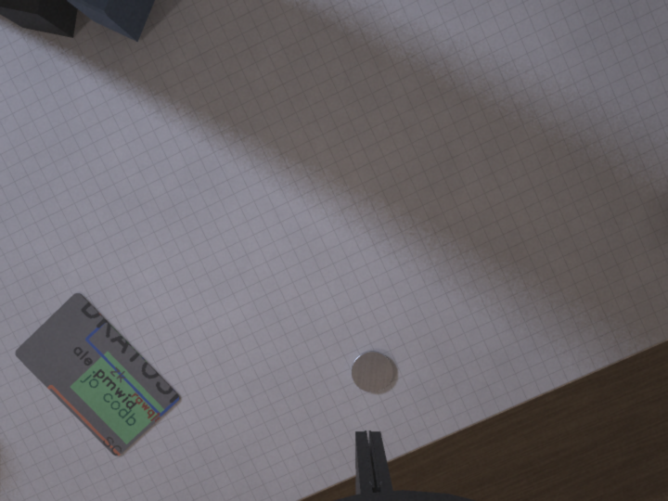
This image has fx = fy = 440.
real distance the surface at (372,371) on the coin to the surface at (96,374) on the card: 0.16 m
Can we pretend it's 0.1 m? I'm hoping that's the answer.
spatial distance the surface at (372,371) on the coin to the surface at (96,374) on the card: 0.16 m
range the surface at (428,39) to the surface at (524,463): 0.468 m
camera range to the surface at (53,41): 0.243 m
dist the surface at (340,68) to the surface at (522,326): 0.177 m
